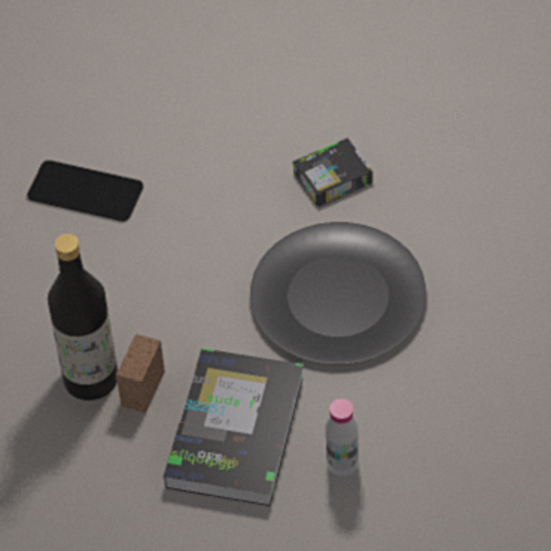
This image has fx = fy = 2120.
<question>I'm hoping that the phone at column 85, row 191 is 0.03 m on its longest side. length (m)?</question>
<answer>0.16 m</answer>
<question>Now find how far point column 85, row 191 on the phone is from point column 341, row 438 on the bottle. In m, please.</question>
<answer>0.62 m</answer>
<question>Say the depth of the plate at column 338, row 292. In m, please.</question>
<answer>2.98 m</answer>
